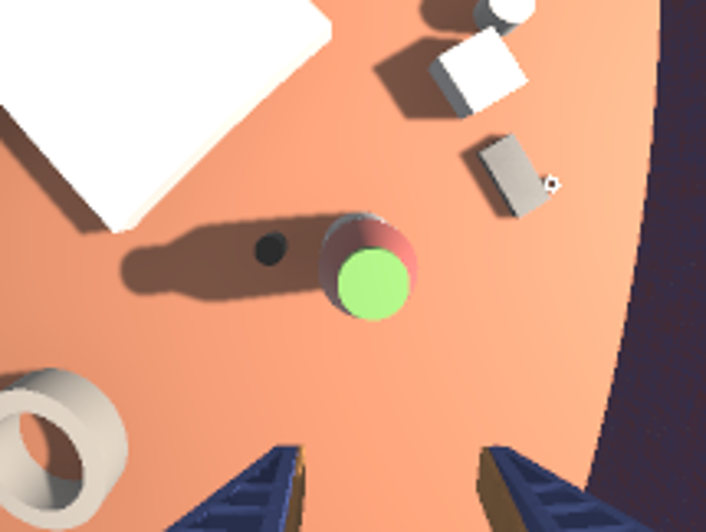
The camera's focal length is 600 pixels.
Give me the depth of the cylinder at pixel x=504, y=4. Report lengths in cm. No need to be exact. approx. 33 cm
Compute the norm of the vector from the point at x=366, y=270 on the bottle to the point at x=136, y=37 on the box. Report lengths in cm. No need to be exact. approx. 21 cm
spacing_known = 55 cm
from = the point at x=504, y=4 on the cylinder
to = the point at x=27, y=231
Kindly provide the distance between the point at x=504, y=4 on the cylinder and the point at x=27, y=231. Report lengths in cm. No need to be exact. 55 cm
